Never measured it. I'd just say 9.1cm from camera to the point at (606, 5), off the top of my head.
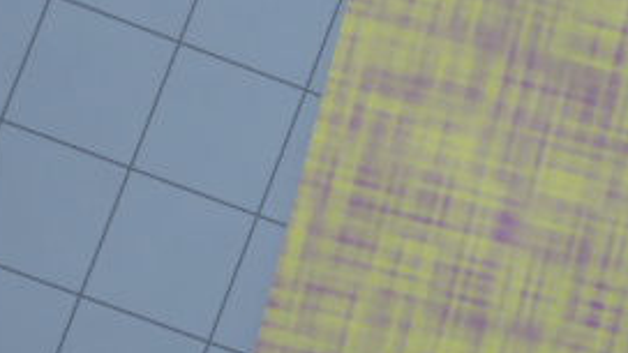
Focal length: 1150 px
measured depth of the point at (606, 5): 24.7cm
